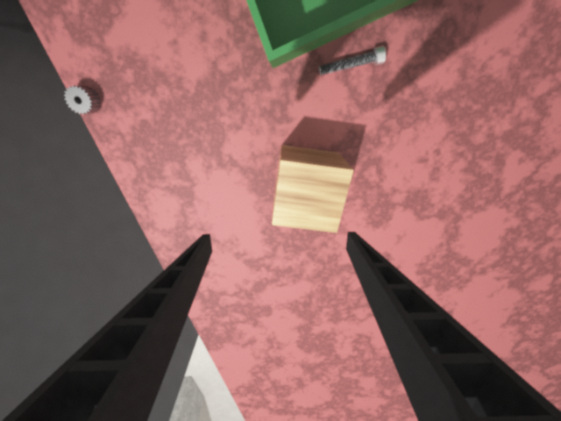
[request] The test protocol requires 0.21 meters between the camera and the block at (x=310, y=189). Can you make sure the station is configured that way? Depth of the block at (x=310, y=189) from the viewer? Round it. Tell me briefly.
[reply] The depth of the block at (x=310, y=189) is 0.2 meters.
